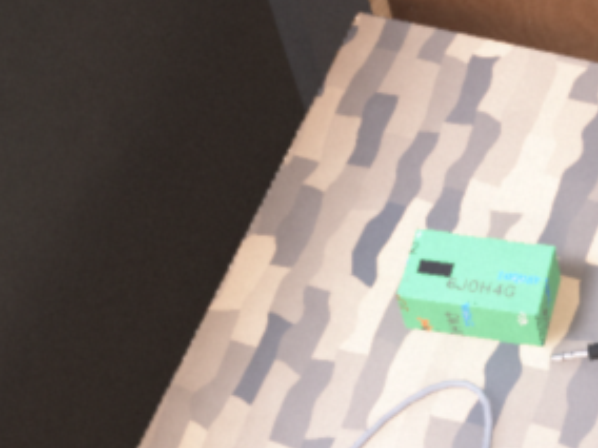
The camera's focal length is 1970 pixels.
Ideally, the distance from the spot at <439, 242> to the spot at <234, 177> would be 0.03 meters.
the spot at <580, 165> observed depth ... 1.67 meters
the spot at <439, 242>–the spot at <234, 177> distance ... 0.36 meters
